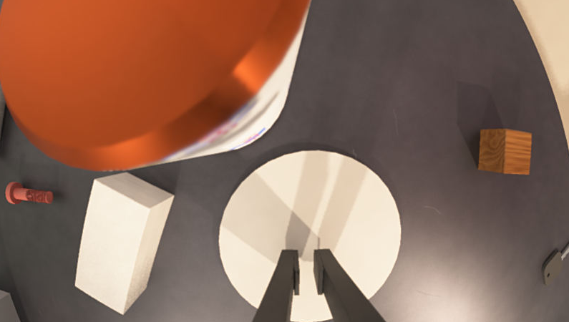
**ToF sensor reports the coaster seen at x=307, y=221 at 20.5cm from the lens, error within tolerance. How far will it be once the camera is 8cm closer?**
12.5cm.

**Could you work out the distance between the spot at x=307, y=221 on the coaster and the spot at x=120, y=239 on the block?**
Roughly 13cm.

